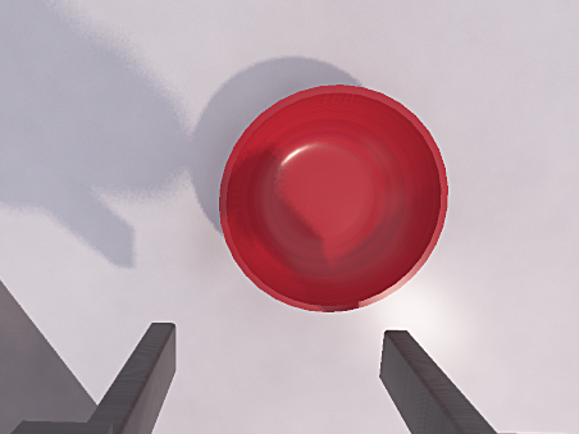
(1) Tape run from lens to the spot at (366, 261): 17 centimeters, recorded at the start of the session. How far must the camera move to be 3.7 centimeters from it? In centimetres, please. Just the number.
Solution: 13.3
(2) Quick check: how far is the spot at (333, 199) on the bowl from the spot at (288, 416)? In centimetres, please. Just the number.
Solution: 13
